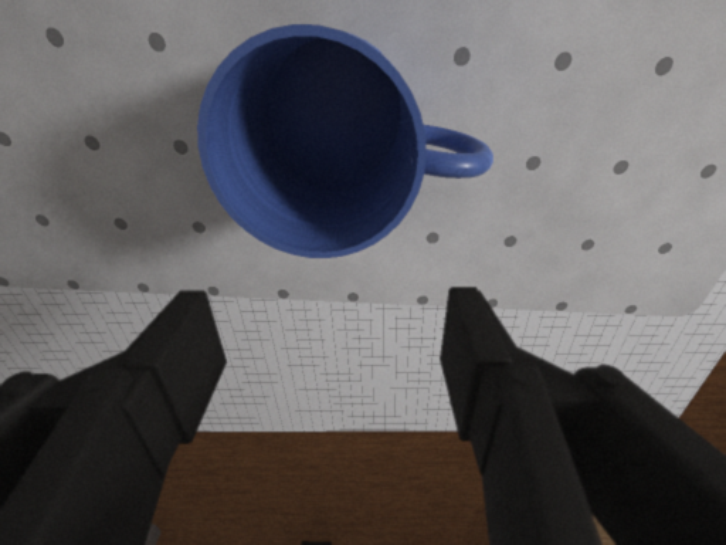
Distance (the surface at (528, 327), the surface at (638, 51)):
19.3 cm
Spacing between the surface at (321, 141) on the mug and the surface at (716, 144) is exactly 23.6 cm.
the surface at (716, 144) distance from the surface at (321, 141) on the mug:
23.6 cm
